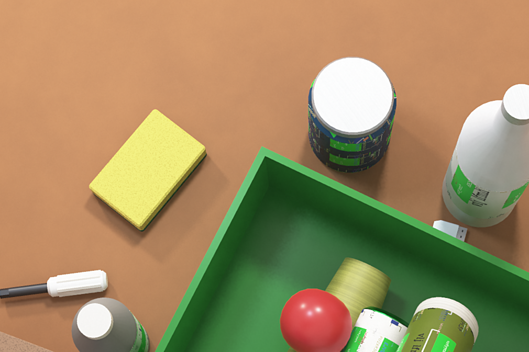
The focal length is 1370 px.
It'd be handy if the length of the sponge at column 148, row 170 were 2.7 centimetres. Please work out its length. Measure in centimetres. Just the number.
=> 10.8
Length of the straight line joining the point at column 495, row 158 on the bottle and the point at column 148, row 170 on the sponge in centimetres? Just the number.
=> 37.7
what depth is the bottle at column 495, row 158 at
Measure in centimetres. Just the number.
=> 118.6
